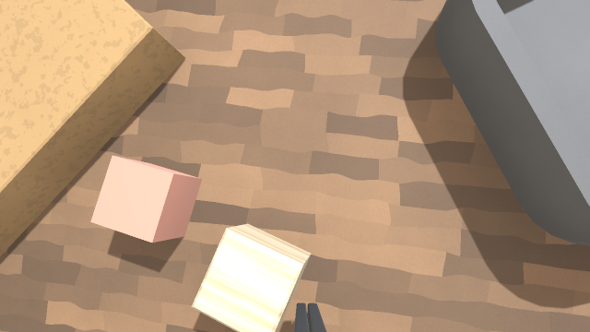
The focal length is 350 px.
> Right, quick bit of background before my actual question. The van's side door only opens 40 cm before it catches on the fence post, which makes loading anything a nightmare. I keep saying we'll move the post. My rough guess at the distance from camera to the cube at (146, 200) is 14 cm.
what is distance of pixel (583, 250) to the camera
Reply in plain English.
14.3 cm.
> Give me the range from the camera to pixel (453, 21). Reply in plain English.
I'd say 13.6 cm.
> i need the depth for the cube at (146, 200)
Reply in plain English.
14.1 cm.
